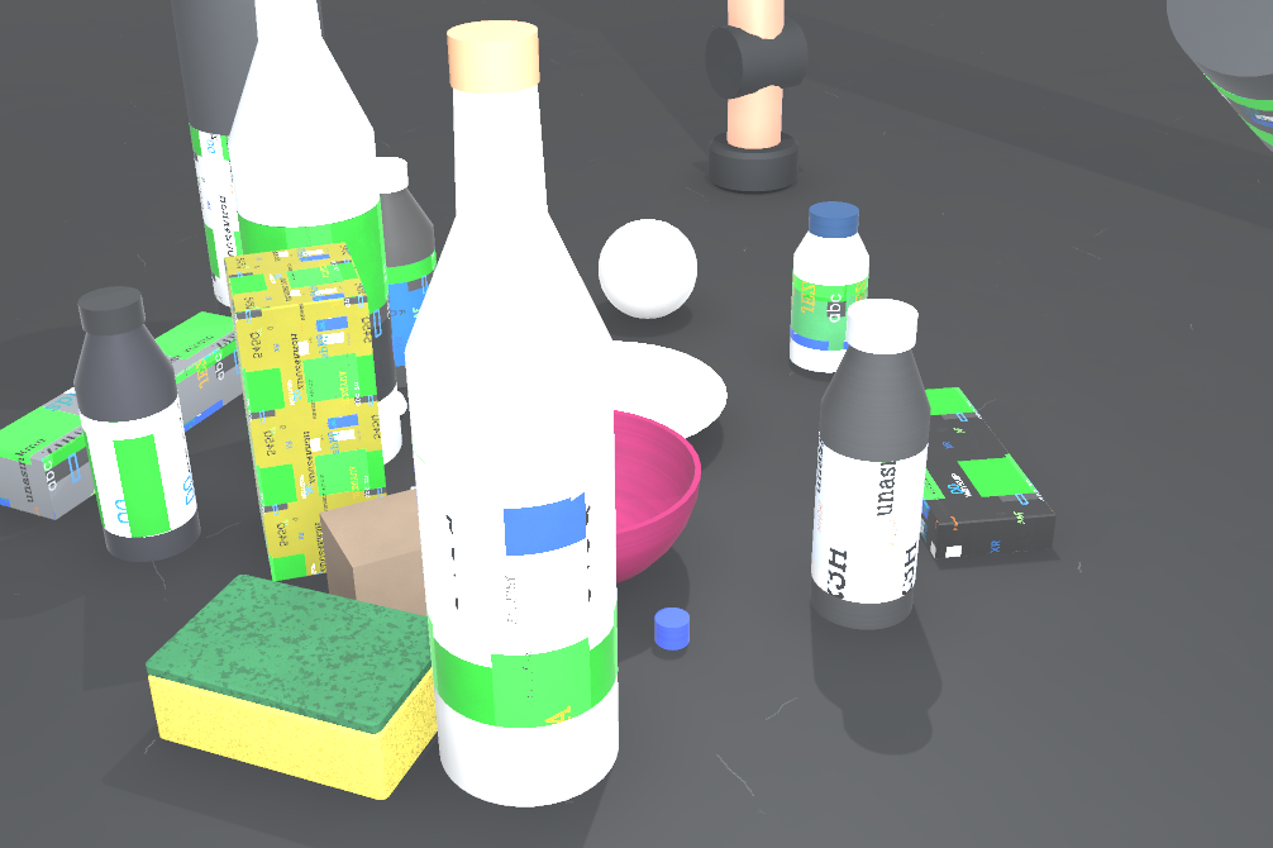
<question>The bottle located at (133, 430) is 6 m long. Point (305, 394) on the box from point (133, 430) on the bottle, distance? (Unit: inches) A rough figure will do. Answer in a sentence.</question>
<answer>That's roughly 4 in.</answer>
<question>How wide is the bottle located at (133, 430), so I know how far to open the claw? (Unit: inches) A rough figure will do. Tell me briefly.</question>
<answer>Just about 2 in.</answer>
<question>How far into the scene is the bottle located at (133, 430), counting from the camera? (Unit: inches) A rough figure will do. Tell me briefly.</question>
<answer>29 in or so.</answer>
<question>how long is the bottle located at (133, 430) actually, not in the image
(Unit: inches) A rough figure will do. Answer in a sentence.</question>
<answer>That 6 m doesn't fit this picture. I'd estimate 6 in.</answer>
